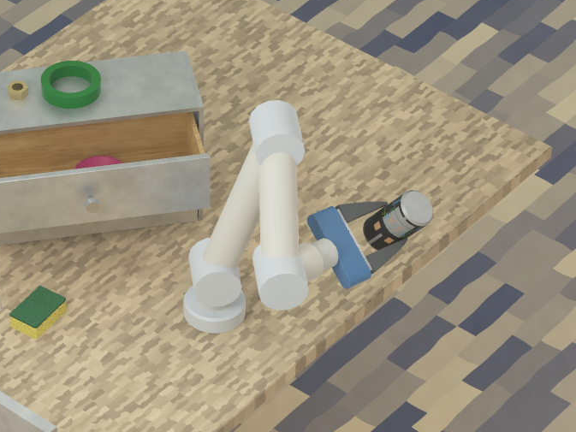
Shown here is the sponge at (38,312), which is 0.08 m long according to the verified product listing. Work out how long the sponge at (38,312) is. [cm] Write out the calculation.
Physical span = 8.0 cm (as stated)
So the length is 8.0 cm.
